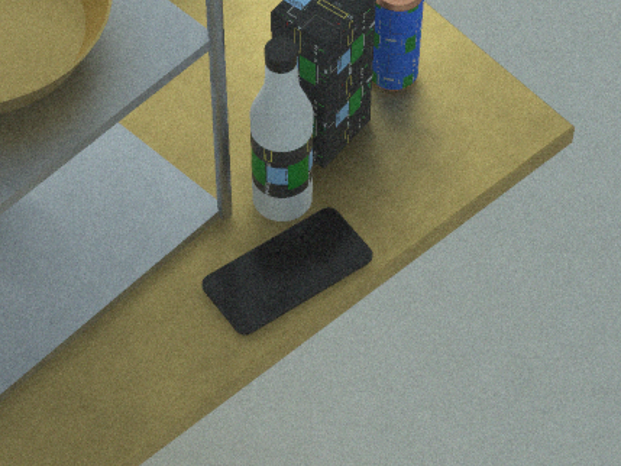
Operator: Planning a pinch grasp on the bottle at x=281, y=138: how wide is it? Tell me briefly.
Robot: Something like 0.06 m.
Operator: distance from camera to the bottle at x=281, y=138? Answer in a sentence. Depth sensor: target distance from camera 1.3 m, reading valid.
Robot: It's 1.3 m, as stated.
